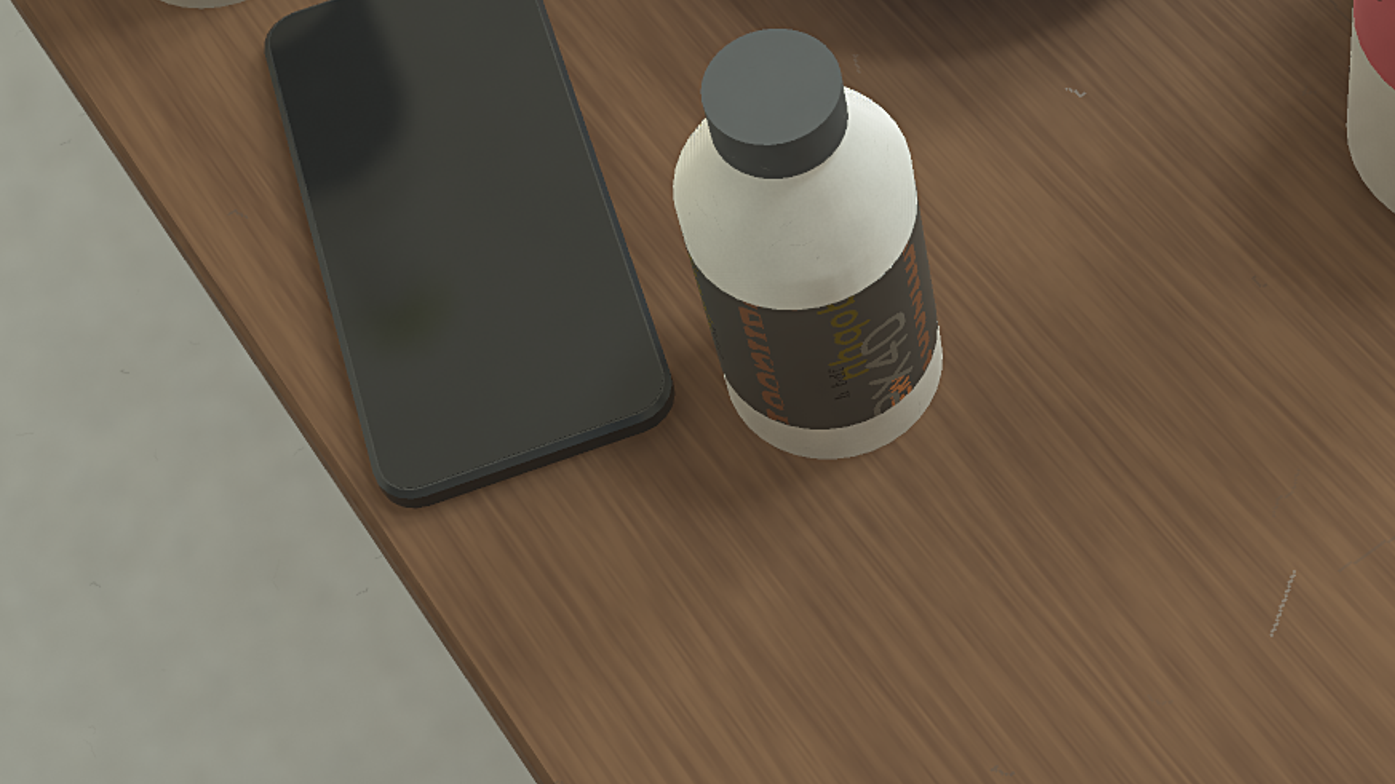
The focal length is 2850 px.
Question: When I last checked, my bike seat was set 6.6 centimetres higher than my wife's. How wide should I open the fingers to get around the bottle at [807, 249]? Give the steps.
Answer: Distance from the camera ≈ 62.9 cm
Opposite edges: (695, 274), (920, 211)
Span in pixels = √((920 − 695)² + (274 − 211)²) = 234 px
Actual span = distance from the camera × span in pixels ÷ focal length = 62.9 × 234 ÷ 2850 = 5.2 cm
